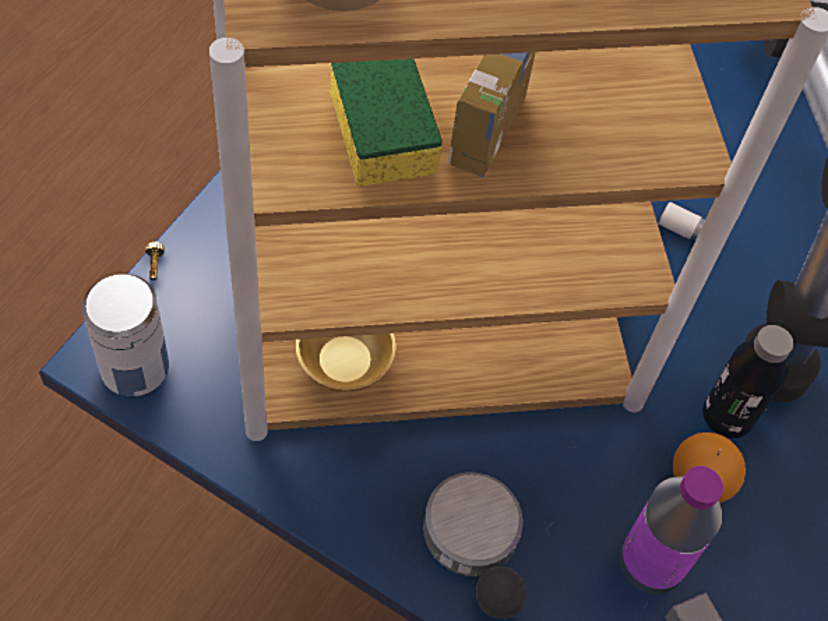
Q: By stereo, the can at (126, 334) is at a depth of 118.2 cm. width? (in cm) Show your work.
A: Depth ~ 118.2 cm (as stated)
Edges: (93, 345), (161, 324)
Apparent size = sqrt((161 - 93)**2 + (345 - 324)**2) = 71 px
Focal length ~ 1220 px
Real size = depth * apparent size / focal length = 118.2 * 71 / 1220 = 6.9 cm
